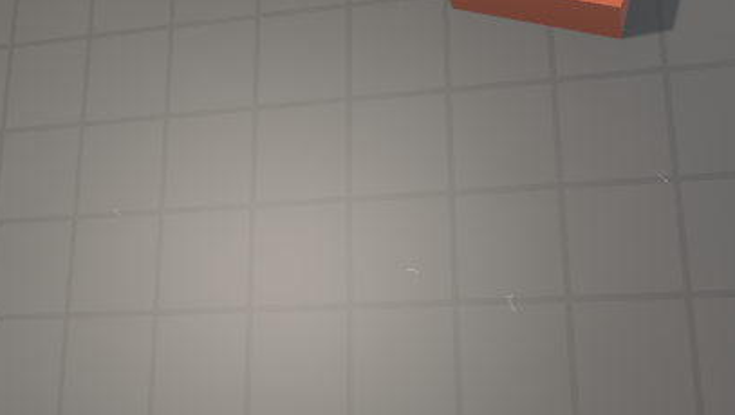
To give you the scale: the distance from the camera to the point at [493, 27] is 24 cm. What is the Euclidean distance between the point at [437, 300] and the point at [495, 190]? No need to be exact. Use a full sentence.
A straight line from the point at [437, 300] to the point at [495, 190] would be 4 cm long.

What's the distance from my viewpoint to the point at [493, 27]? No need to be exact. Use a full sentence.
Along the camera's viewing axis, the point at [493, 27] is 24 cm out.

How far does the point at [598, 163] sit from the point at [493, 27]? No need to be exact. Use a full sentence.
Between the point at [493, 27] and the point at [598, 163], the distance is 5 cm.

